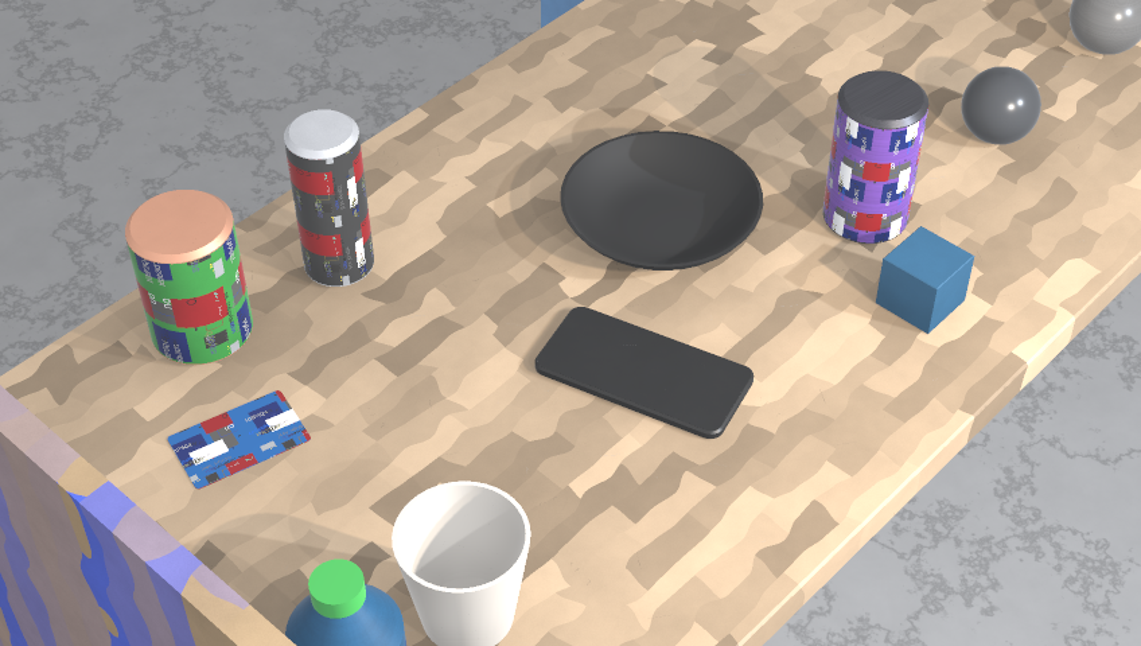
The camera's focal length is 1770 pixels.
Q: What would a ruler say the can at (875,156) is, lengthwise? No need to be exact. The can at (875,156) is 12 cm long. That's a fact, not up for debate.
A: 12 cm
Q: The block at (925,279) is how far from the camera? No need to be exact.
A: 115 cm
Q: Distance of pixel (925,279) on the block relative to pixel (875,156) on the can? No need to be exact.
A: 9 cm
